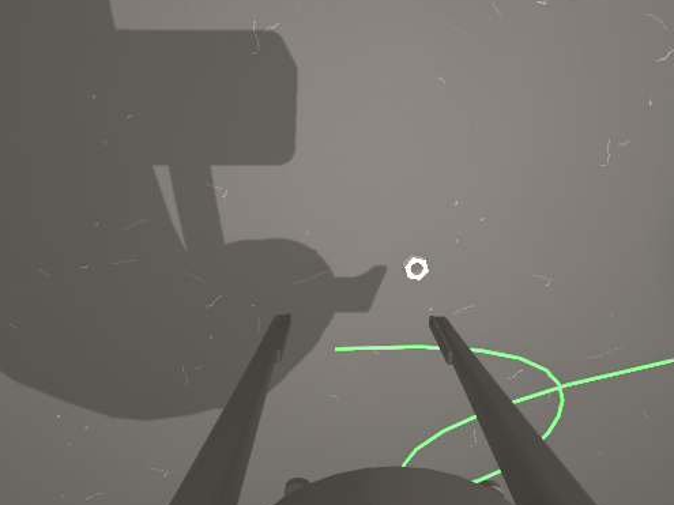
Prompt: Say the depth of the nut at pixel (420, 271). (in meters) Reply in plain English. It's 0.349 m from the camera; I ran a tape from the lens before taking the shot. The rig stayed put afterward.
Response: The z-distance from the camera to the nut at pixel (420, 271) is 0.349 meters.

